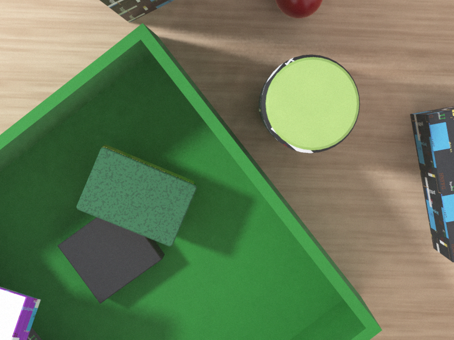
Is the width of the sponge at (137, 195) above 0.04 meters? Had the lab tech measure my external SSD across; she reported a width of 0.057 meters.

Yep.

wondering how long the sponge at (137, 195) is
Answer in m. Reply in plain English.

That's around 0.086 meters.

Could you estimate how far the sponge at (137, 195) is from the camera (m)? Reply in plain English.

The camera is 0.725 meters from the sponge at (137, 195).

